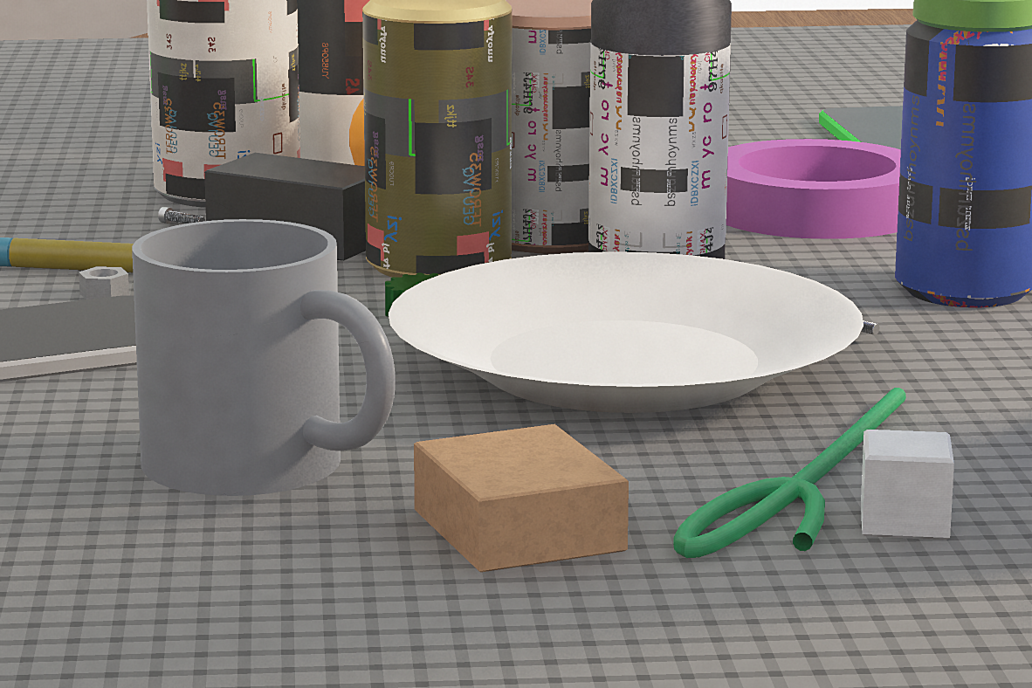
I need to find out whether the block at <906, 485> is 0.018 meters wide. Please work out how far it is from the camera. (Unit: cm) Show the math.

True size ≈ 2.9 cm
Endpoints: (862, 482), (952, 486)
Size in the image = √((952 − 862)² + (486 − 482)²) = 90 px
Focal length ≈ 2670 px
Distance from the camera = focal length × true size / size in the image = 2670 × 2.9 / 90 = 86.0 cm
